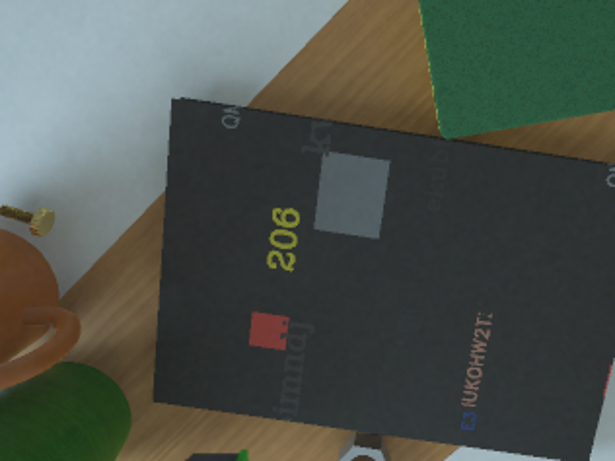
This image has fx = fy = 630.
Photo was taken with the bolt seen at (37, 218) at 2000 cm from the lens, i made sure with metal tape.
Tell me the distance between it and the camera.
I think there's been a mix-up: it looks like 34.1 cm, not 2000 cm.
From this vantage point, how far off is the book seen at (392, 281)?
It's roughly 31.7 cm from the lens.
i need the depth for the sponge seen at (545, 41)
Roughly 25.8 cm from the viewpoint.
